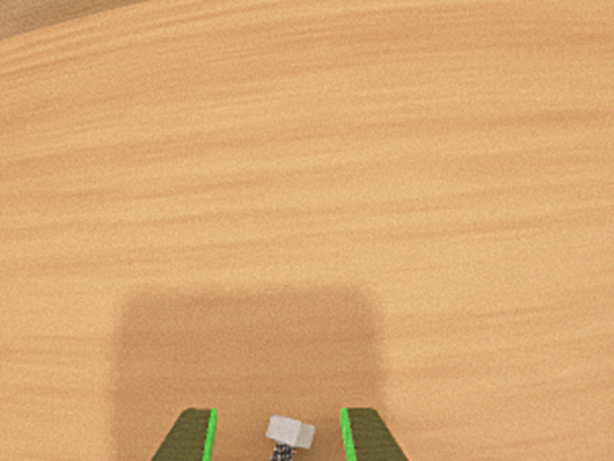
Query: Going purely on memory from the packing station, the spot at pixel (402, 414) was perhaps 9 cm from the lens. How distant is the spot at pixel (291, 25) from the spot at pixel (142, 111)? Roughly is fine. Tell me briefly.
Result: Close to 6 cm.
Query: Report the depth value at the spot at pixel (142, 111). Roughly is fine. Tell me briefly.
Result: About 17 cm from the camera.
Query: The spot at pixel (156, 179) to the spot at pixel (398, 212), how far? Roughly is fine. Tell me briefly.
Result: They're about 8 cm apart.
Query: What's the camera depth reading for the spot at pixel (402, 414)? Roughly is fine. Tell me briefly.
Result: Around 12 cm.
